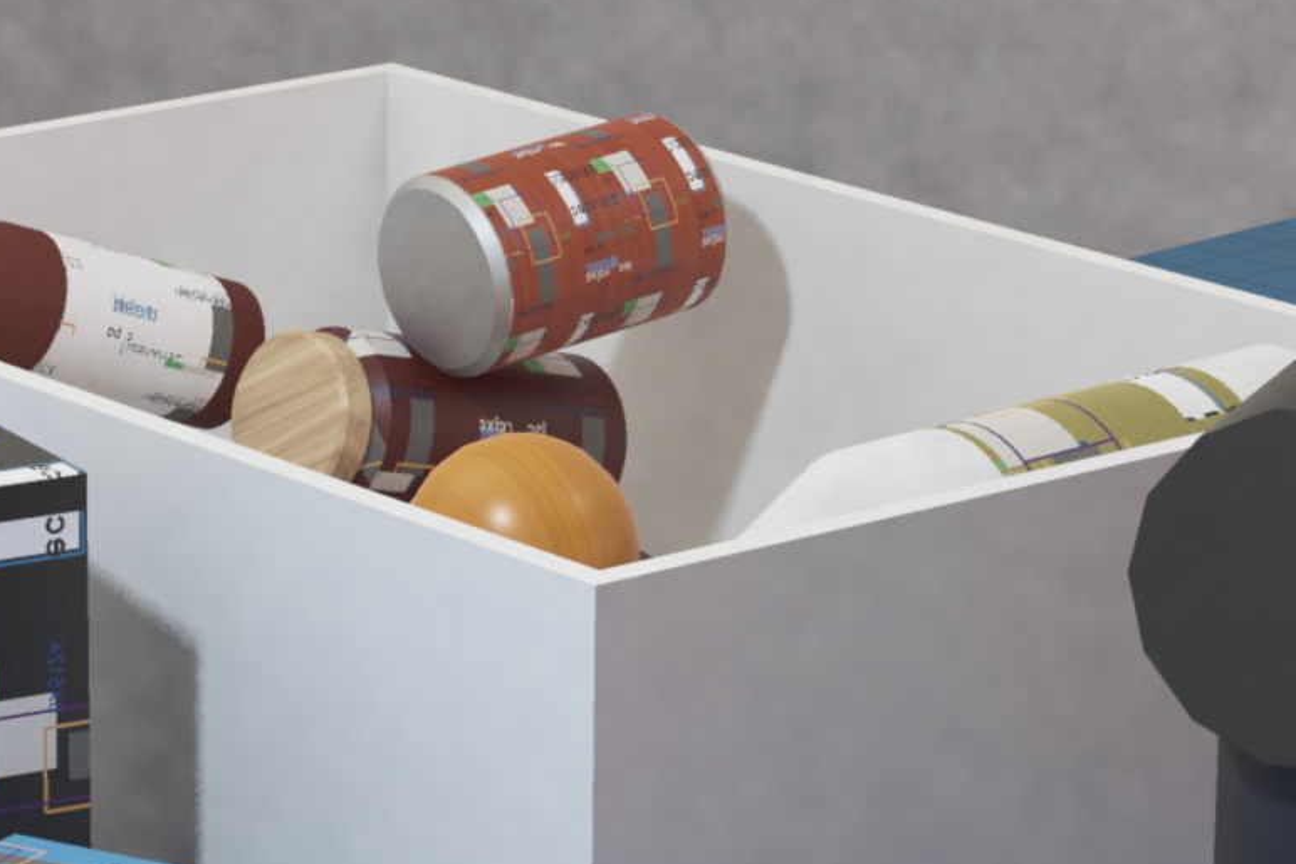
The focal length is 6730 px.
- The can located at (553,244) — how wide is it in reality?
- About 0.07 m
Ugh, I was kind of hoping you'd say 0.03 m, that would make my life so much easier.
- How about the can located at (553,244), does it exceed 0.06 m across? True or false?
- True
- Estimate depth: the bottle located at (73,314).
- About 2.39 m
